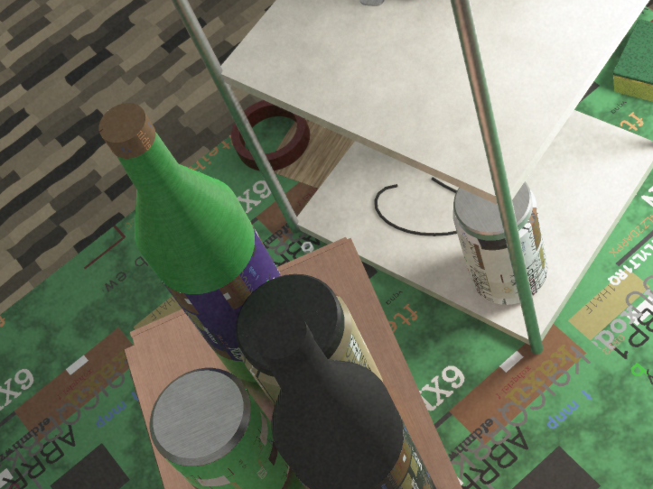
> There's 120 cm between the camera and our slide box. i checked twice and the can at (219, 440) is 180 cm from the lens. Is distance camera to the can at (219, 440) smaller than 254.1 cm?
yes
